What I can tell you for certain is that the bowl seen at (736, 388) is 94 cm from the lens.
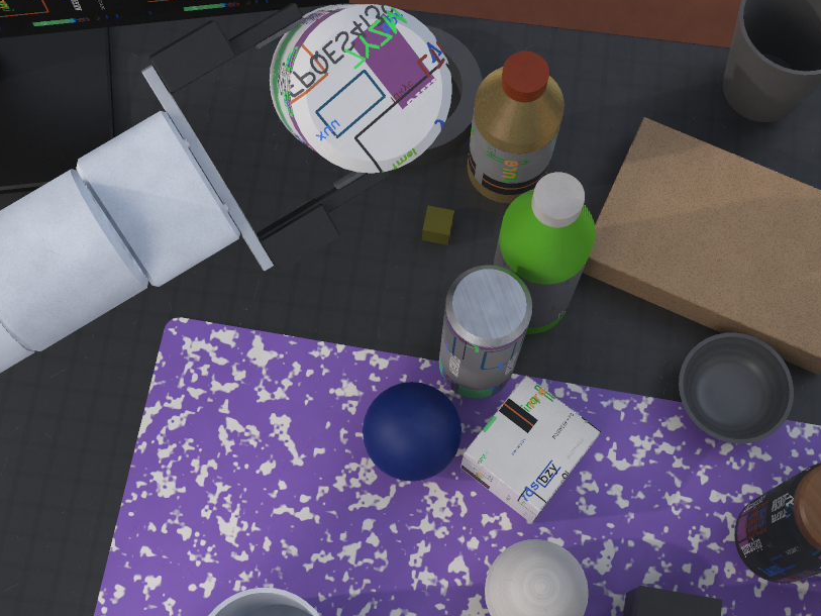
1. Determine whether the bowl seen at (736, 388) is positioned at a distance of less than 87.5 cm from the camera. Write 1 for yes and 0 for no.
0
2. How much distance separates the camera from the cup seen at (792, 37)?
approximately 100.2 cm
